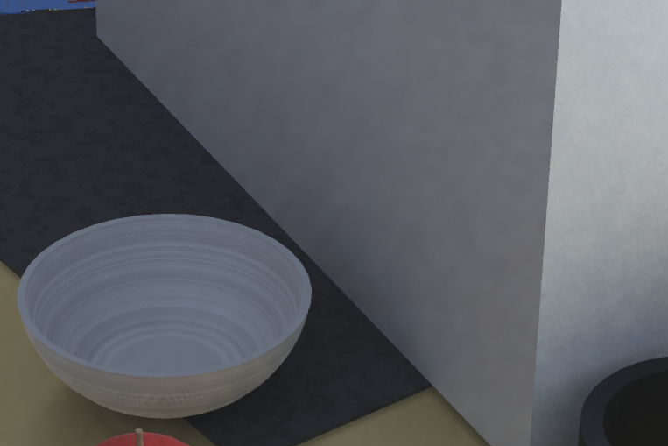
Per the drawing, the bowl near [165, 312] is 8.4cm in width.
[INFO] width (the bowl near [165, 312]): 8.4cm.
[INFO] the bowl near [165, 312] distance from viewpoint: 82.4cm.
